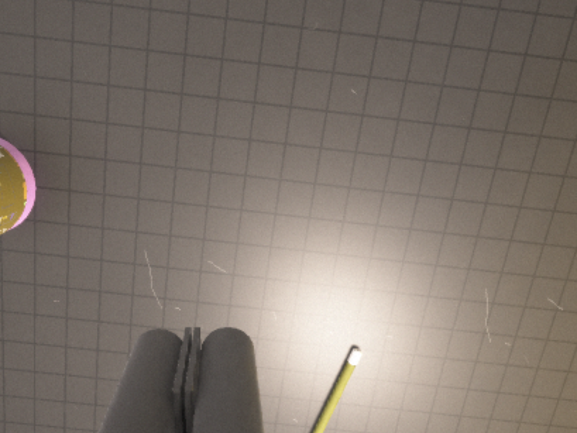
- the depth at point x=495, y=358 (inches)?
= 15.3
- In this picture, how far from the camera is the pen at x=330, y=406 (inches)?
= 14.7
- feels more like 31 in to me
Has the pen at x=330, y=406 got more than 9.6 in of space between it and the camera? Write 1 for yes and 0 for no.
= 1
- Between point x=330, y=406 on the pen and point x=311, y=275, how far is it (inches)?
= 4.1
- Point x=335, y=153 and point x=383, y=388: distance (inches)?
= 7.2
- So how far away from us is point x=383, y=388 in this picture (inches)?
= 15.1
